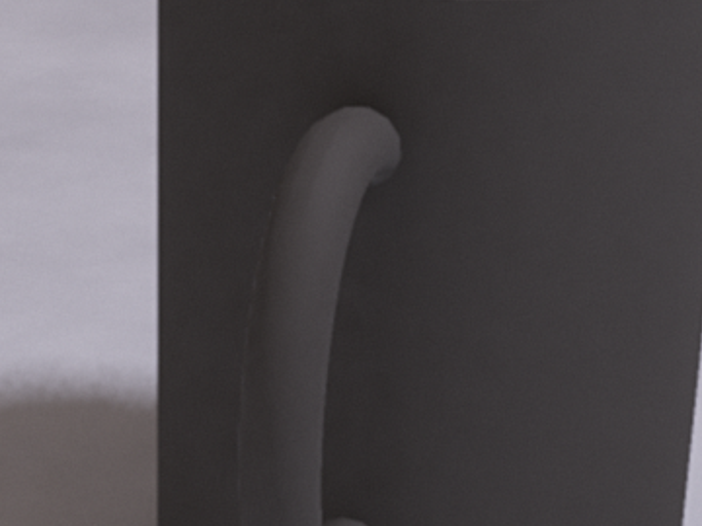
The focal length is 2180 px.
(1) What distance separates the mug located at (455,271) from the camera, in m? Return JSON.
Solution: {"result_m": 0.281}
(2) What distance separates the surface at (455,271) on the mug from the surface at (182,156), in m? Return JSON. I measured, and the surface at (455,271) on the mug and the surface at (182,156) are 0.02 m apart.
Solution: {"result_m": 0.02}
